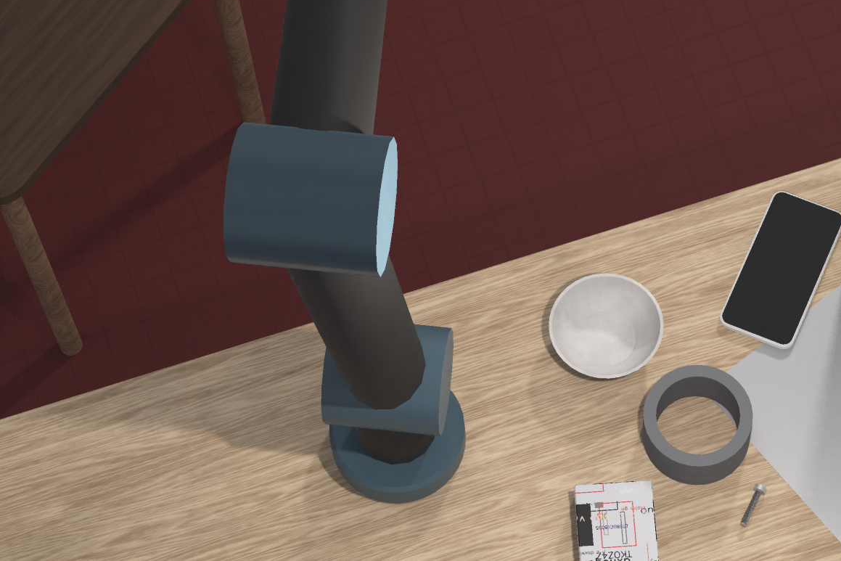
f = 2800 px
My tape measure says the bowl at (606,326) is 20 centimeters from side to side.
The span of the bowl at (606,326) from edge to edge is 20 centimeters.
